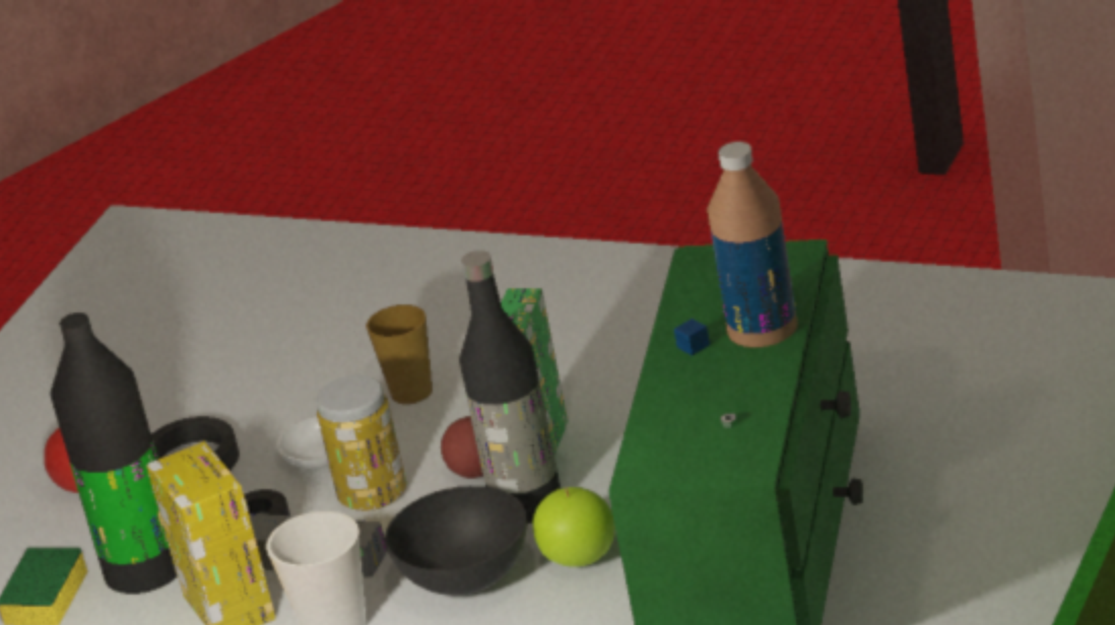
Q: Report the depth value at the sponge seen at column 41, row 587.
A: 3.72 m
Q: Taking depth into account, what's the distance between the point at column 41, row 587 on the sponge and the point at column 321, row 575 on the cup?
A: 0.35 m
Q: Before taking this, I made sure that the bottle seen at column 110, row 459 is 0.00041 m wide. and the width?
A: That 0.00041 m doesn't fit this picture. I'd estimate 0.09 m.
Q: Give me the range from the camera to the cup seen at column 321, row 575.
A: 3.54 m
